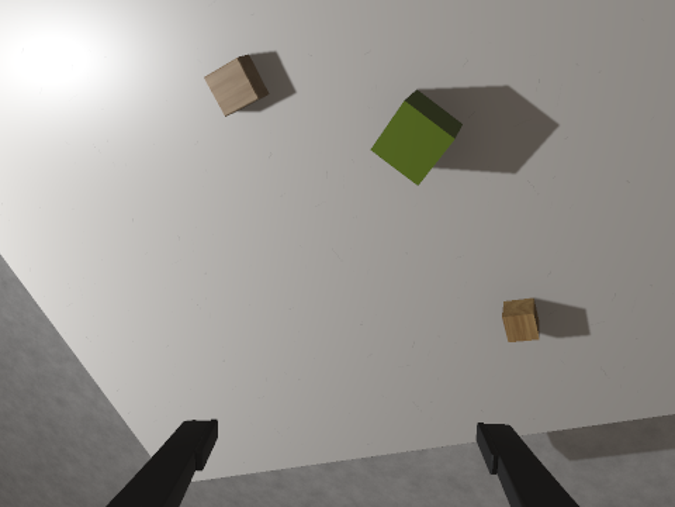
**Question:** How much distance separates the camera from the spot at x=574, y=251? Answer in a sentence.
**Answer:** I'd estimate 0.401m.

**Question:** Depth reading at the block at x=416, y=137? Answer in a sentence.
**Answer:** It's about 0.359m away.

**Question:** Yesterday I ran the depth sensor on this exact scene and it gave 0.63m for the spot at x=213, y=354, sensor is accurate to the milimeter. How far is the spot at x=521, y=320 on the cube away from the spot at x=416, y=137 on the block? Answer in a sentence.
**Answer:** I get 0.183m.

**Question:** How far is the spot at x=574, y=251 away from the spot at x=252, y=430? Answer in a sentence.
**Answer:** I get 0.442m.

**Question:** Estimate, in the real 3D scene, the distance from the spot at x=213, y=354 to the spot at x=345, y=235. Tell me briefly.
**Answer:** Straight line: 0.241m.

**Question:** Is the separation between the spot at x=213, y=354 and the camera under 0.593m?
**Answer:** no

